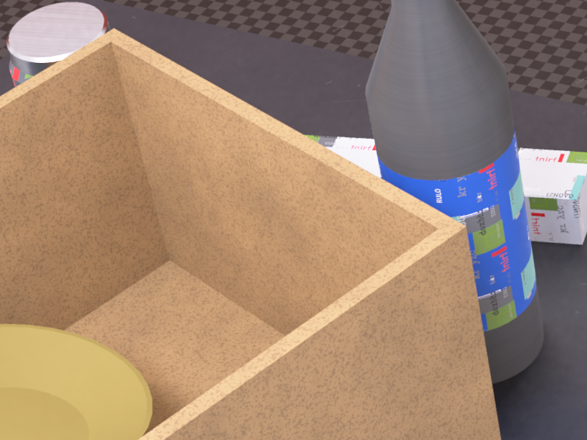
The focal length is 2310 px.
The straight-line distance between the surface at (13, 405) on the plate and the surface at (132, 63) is 21 cm.
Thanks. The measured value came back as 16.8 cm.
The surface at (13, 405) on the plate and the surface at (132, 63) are 16.8 cm apart.
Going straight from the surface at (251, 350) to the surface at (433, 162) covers 16.8 cm.
